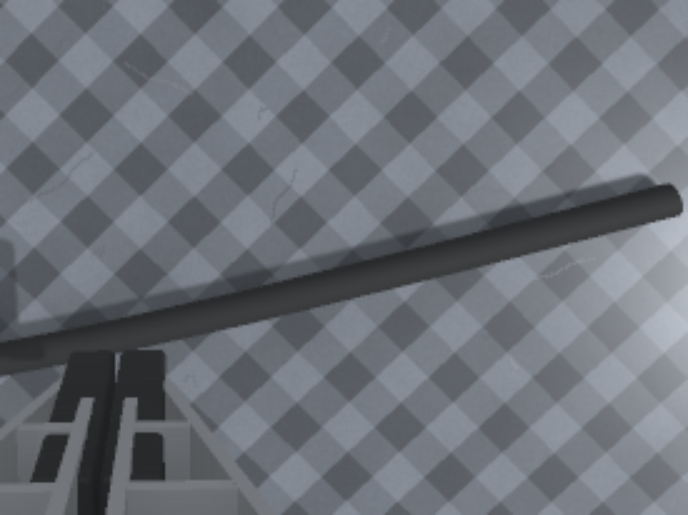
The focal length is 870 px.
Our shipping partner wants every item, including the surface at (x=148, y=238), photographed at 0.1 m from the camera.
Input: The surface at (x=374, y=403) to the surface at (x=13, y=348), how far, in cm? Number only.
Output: 7.6
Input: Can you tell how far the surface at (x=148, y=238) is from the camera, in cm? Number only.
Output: 17.5
